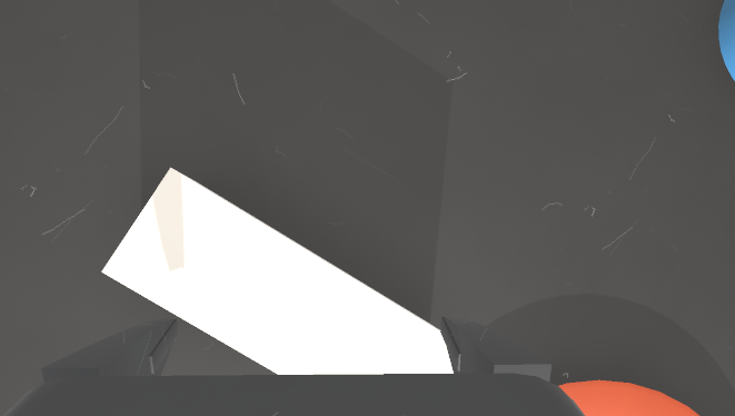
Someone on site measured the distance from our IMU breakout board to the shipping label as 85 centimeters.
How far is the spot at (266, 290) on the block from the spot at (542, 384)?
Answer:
10.3 centimeters.
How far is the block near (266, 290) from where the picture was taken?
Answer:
16.8 centimeters.
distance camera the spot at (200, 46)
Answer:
21.4 centimeters.
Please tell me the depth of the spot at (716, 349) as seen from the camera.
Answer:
26 centimeters.
